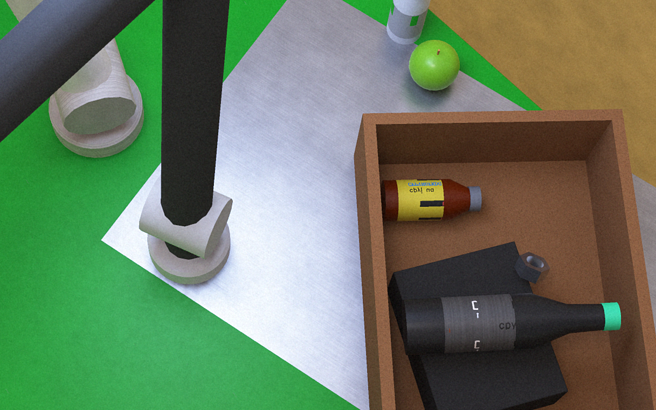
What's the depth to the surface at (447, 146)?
1.47 meters
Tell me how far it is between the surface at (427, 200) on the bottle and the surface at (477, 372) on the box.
0.22 meters
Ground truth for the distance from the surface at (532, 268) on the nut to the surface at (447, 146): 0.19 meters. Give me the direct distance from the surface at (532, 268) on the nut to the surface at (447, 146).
0.19 meters
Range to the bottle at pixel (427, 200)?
1.46 meters
